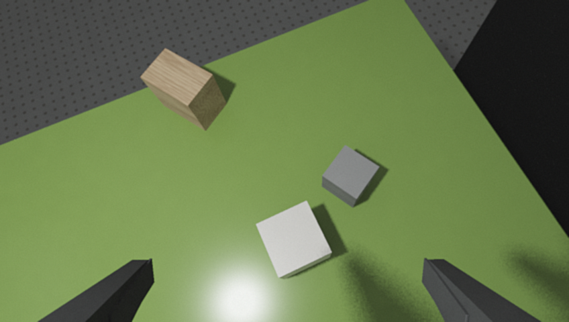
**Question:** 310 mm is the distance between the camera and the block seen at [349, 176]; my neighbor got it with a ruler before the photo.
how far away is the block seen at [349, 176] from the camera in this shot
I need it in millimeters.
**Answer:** 310 mm

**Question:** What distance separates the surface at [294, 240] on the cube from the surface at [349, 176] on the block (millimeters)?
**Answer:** ~74 mm

